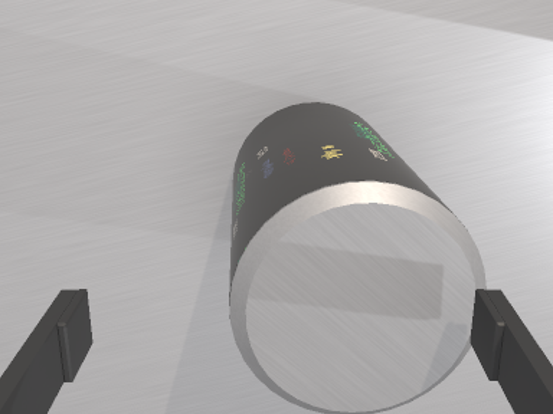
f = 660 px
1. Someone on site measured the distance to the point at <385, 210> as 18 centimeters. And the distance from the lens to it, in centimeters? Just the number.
18
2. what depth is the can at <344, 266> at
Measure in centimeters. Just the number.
18.5
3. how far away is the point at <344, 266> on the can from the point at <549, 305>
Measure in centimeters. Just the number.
21.7
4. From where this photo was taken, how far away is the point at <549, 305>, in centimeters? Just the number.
35.5
